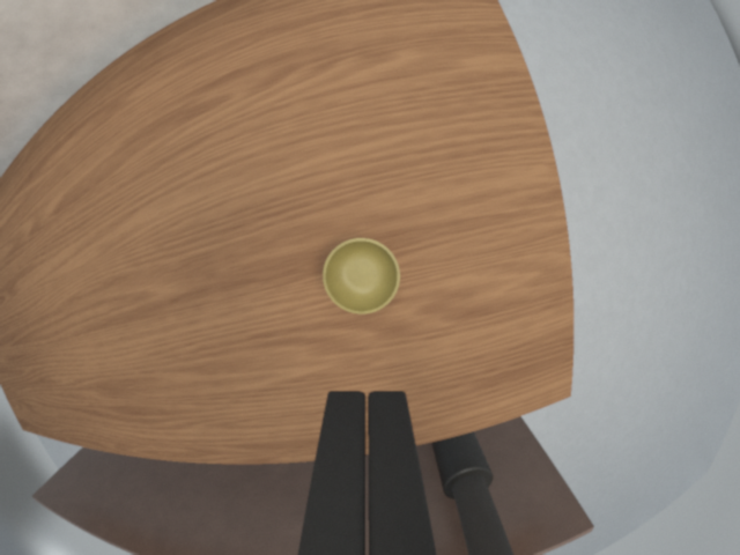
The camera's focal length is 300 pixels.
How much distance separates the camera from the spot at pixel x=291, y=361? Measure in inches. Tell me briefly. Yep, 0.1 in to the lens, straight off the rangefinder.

About 15.4 in, going by the photo. Is 0.1 in a typo?

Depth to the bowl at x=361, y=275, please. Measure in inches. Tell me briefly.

The camera is 14.3 in from the bowl at x=361, y=275.

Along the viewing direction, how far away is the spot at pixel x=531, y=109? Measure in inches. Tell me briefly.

Approximately 12.7 in.

